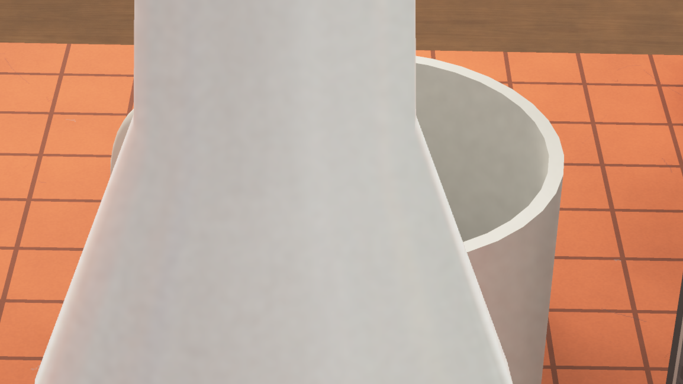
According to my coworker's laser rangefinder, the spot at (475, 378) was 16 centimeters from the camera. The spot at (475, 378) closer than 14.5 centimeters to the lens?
No
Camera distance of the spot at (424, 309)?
The camera is 15.3 centimeters from the spot at (424, 309).
